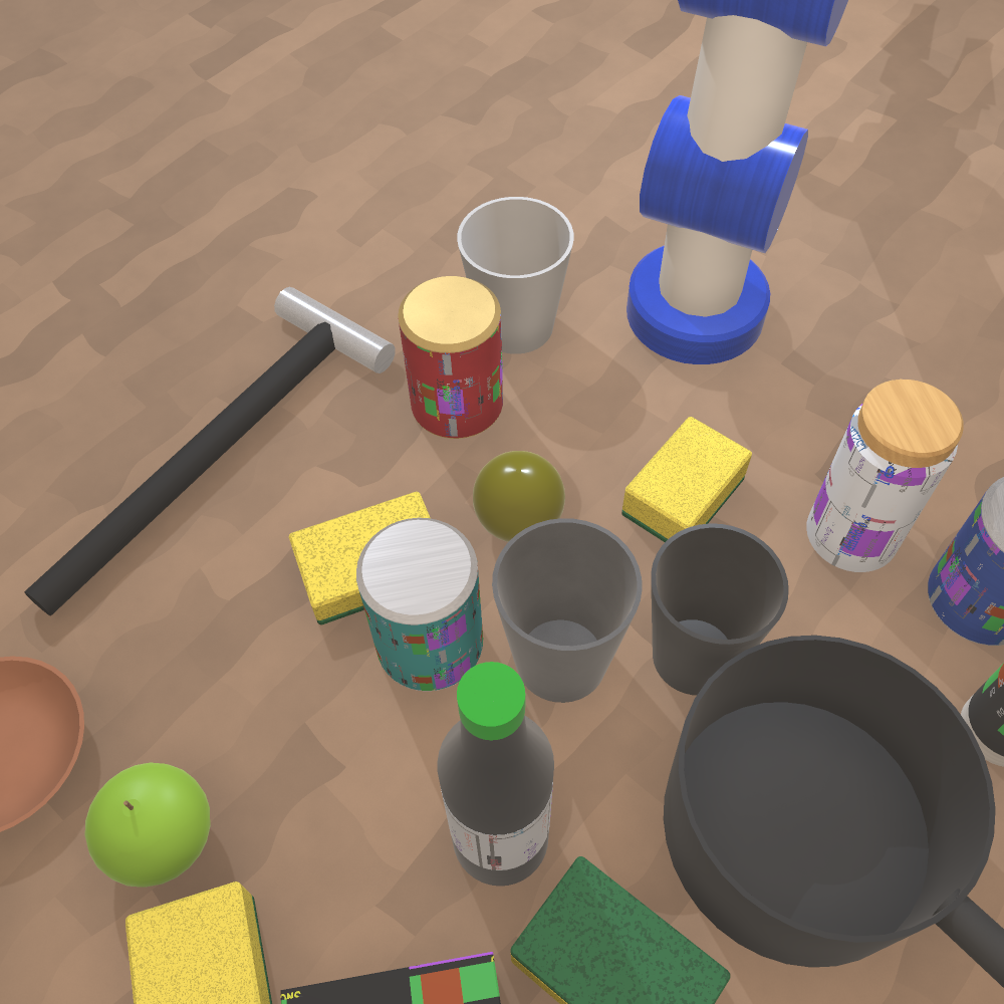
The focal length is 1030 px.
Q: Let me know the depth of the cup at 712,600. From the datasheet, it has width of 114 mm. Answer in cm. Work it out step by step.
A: Physical size ≈ 11.4 cm (from the question)
Edges: (652, 641), (768, 547)
Size in the image = √((768 - 652)² + (641 - 547)²) = 149 px
Distance from the camera = focal length × physical size / size in the image = 1030 × 11.4 / 149 = 78.8 cm
